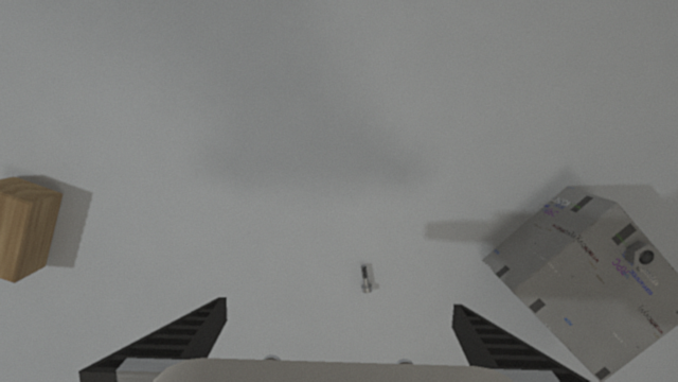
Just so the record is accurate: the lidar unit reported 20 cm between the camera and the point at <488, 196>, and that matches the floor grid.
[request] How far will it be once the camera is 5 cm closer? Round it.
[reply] 15 cm
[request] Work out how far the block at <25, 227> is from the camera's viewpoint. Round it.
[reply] 18 cm
